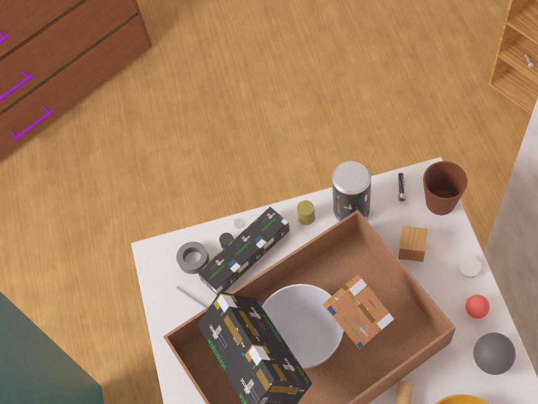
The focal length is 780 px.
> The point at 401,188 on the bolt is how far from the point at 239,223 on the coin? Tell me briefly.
Close to 0.3 meters.
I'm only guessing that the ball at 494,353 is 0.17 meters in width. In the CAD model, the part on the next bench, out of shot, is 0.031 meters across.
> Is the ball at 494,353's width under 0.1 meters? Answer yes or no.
yes
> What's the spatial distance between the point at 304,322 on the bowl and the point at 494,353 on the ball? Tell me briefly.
About 0.32 meters, straight-line.
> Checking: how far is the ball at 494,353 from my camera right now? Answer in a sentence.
It's roughly 1.22 meters from the lens.
